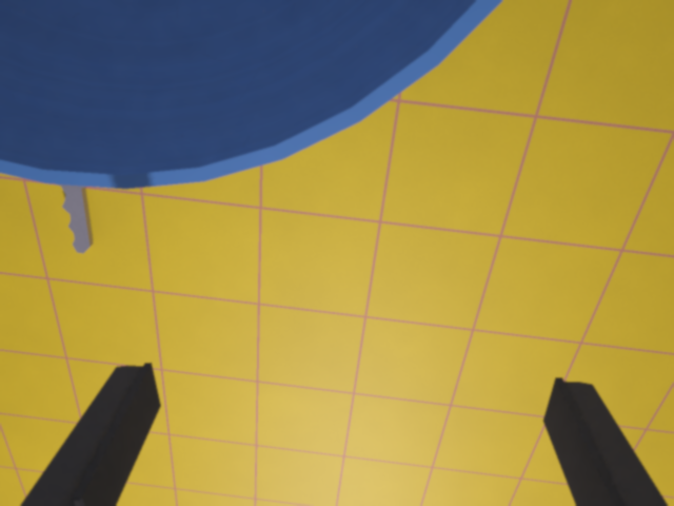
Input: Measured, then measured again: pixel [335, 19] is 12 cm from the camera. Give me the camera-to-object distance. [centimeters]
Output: It's 12 cm away.
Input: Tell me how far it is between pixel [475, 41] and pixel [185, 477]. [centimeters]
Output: Straight line: 24.5 cm.
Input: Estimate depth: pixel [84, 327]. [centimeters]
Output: Depth: 22.2 cm.
